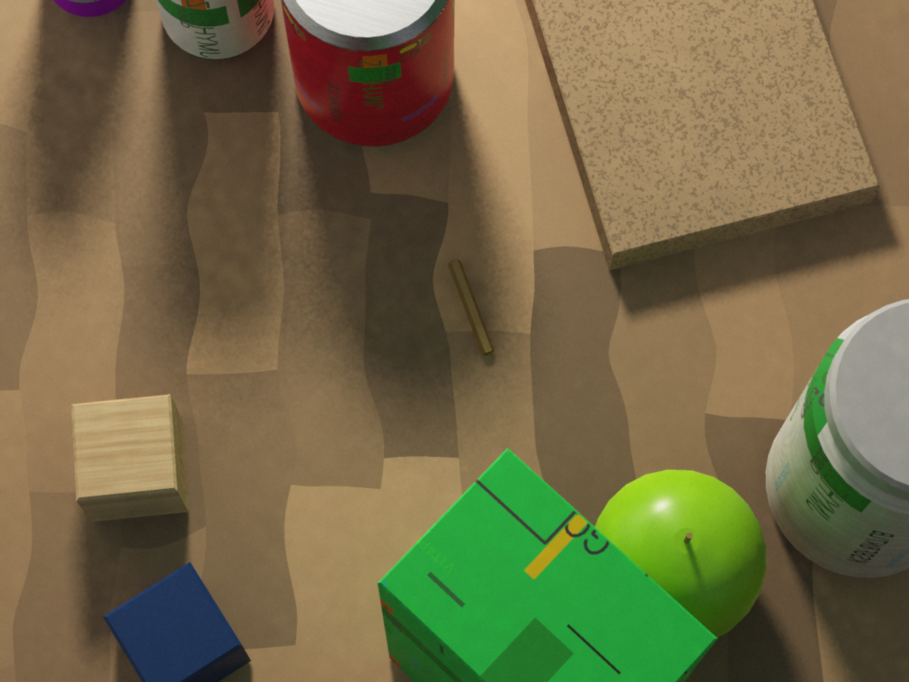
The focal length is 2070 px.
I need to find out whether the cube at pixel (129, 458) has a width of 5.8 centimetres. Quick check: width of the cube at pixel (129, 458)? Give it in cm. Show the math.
Distance ≈ 87.3 cm
Edges: (74, 463), (183, 452)
Size in the image = sqrt((183 - 74)^2 + (463 - 452)^2) = 110 px
Actual size = distance * size in the image / focal length = 87.3 * 110 / 2070 = 4.6 cm
